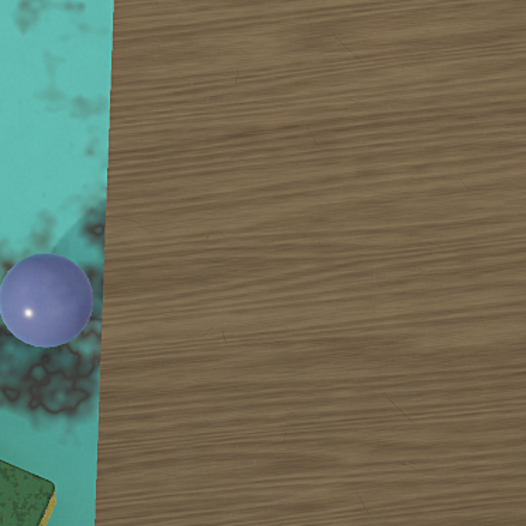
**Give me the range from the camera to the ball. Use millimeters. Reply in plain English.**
The ball sits 1197 mm from the camera.

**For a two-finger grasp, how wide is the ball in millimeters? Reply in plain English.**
The ball measures 42 mm across.

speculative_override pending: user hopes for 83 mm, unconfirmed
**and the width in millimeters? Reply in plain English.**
In reality, the ball is 42 mm wide.

